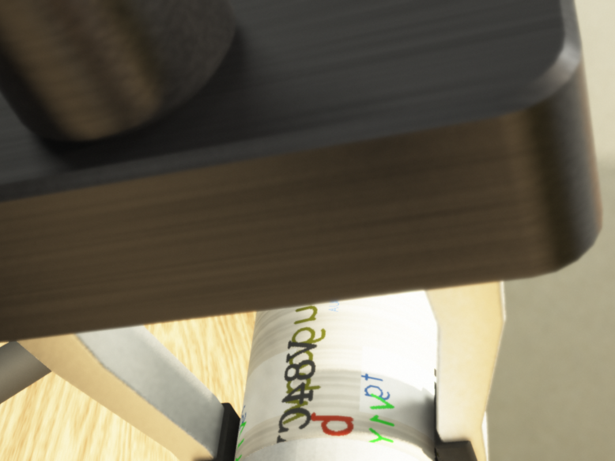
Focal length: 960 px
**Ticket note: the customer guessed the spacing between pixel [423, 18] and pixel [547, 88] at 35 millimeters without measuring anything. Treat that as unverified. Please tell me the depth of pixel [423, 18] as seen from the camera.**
~158 millimeters

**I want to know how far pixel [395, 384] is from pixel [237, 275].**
~97 millimeters

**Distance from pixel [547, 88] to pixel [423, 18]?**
~28 millimeters

